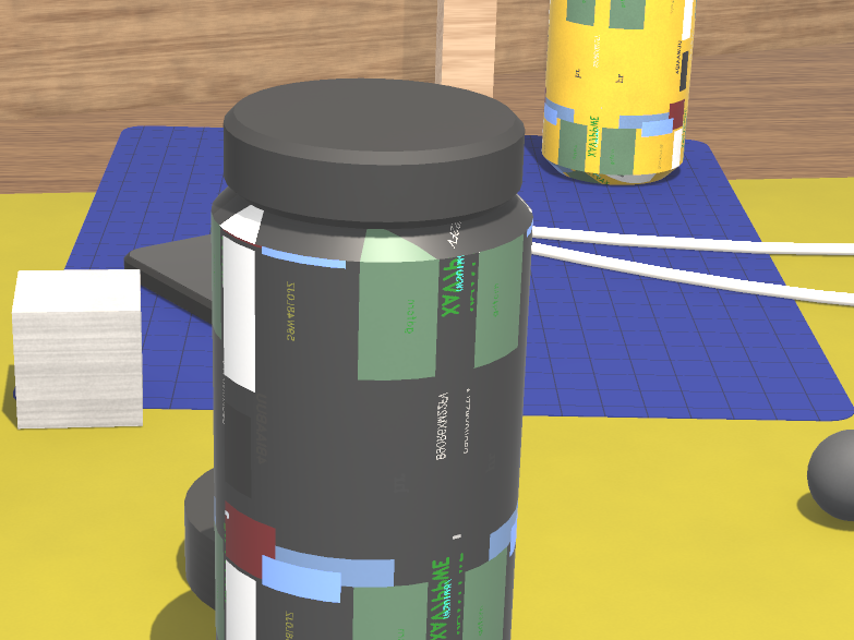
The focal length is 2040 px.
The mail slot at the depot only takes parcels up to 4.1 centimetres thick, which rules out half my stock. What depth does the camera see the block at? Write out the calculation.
True span ≈ 3.6 cm
Edge pixels: (14, 349), (141, 347)
Span in pixels = sqrt((141 - 14)^2 + (349 - 347)^2) = 127 px
Depth = focal length * true span / span in pixels = 2040 * 3.6 / 127 = 57.8 cm
